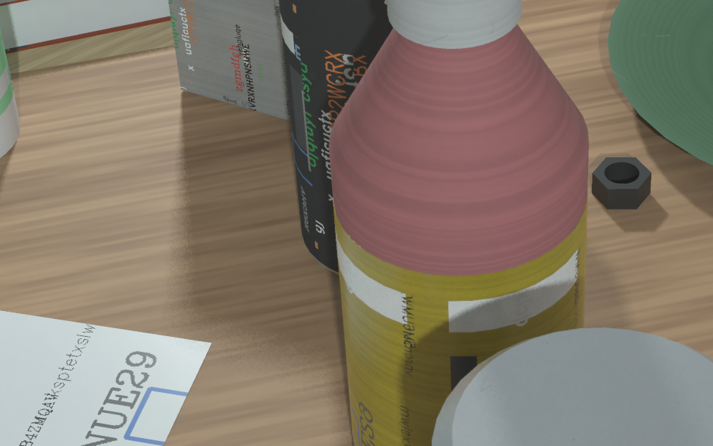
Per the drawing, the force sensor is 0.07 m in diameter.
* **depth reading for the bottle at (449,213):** 0.428 m
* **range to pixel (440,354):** 0.455 m
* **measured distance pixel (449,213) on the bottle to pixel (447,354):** 0.043 m
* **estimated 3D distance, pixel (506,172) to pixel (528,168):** 0.005 m
